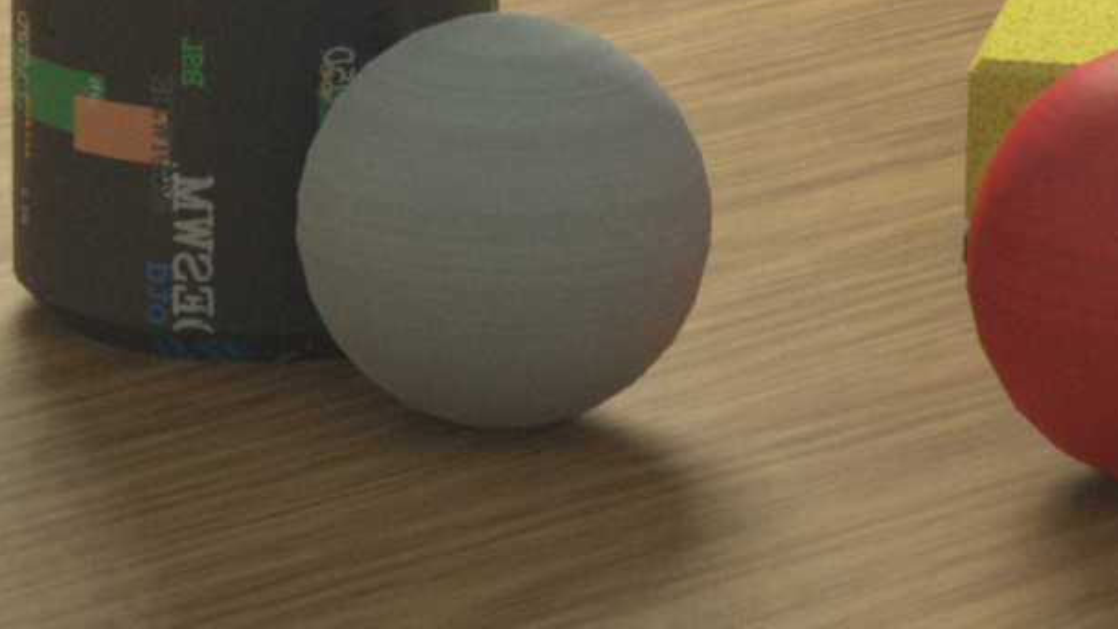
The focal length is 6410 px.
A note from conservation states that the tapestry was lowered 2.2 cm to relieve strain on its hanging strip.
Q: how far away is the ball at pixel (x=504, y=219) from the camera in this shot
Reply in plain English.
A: Estimated at 84.8 cm.
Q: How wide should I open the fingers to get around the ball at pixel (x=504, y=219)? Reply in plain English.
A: Just about 5.6 cm.
